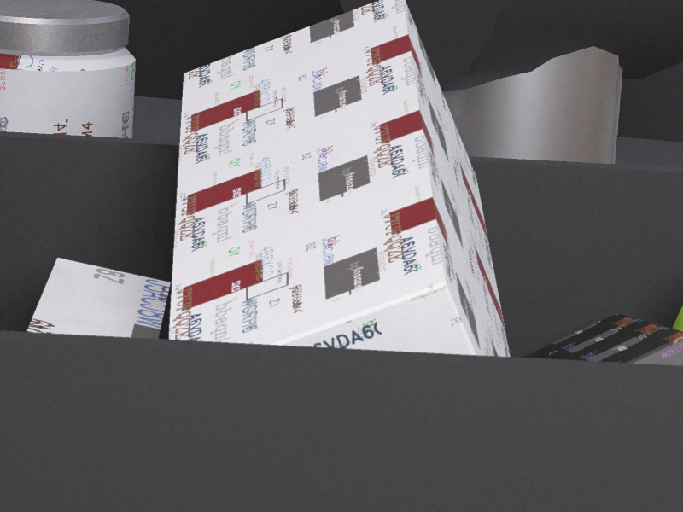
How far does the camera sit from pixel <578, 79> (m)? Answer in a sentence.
I'd say 1.018 m.
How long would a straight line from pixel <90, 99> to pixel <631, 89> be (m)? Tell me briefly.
Around 0.618 m, point to point.
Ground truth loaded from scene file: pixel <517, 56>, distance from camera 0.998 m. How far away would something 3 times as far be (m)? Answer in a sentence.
That would be 2.994 m.
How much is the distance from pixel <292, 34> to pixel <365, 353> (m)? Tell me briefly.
0.209 m
